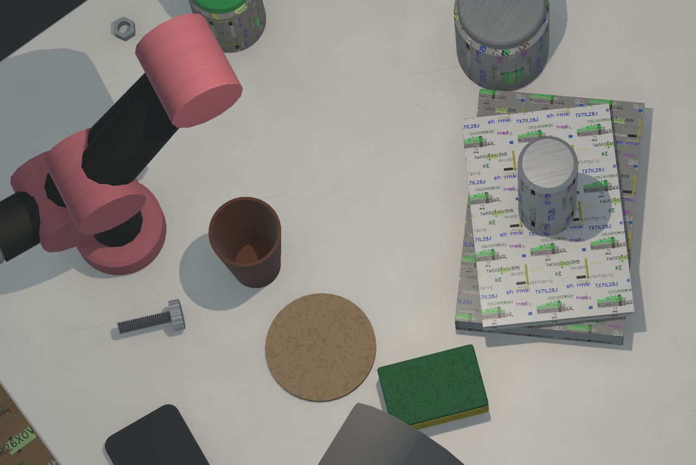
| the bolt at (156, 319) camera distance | 247cm |
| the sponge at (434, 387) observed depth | 242cm |
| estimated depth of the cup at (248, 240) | 249cm |
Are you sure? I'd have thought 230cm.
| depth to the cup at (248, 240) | 249cm |
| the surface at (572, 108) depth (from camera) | 247cm |
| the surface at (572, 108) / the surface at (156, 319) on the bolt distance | 43cm |
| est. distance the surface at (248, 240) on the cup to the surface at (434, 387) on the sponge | 23cm |
